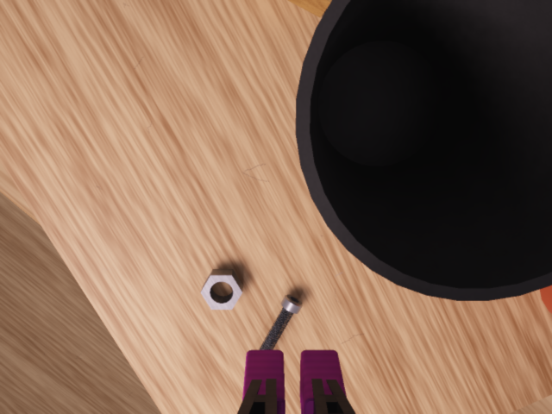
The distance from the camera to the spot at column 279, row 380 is 132 mm.
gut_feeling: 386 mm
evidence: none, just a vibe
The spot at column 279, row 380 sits 132 mm from the camera.
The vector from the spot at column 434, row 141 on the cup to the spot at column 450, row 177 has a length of 35 mm.
